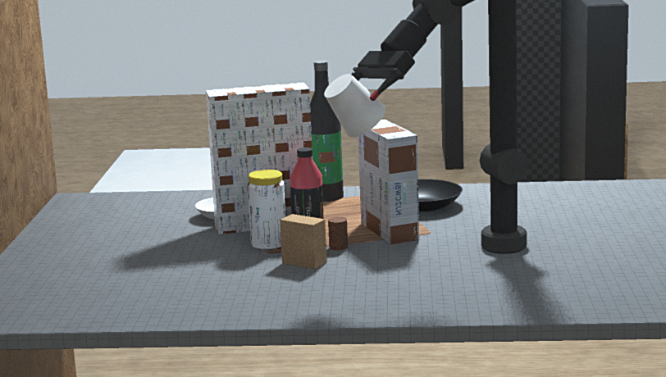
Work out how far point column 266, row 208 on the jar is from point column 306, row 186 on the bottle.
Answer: about 0.1 metres
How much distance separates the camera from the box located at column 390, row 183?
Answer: about 2.42 metres
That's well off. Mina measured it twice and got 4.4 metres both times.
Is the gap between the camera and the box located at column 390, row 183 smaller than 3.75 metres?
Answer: no
